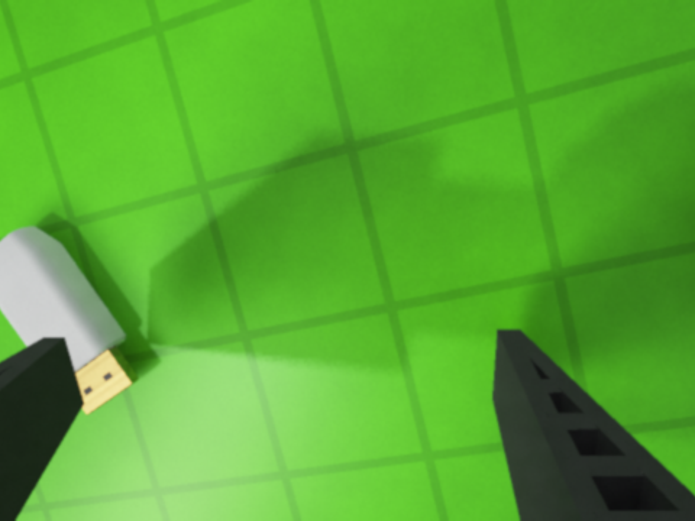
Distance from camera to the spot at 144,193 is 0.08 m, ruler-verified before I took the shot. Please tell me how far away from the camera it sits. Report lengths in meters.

0.08 metres

